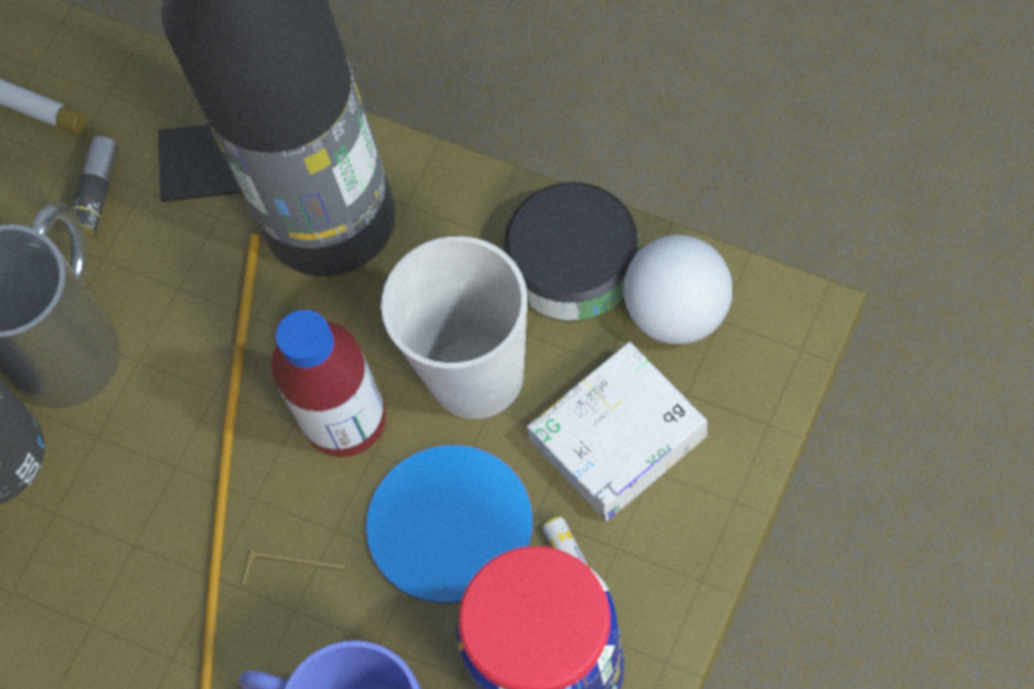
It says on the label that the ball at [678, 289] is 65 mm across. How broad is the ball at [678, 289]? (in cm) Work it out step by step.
Real span = 6.5 cm (given)
No estimate is needed, so the answer is 6.5 cm.
